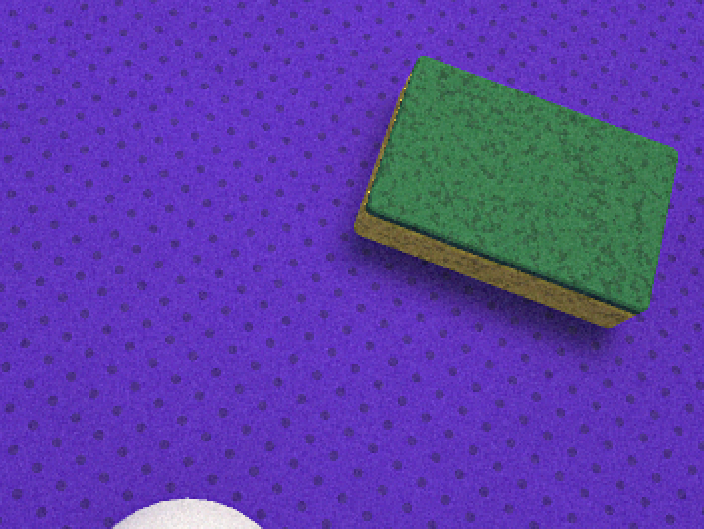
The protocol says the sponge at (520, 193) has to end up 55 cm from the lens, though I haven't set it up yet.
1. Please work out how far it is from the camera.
32.5 cm
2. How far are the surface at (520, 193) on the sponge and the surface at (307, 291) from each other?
8.6 cm
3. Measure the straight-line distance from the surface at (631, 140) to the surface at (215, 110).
16.1 cm
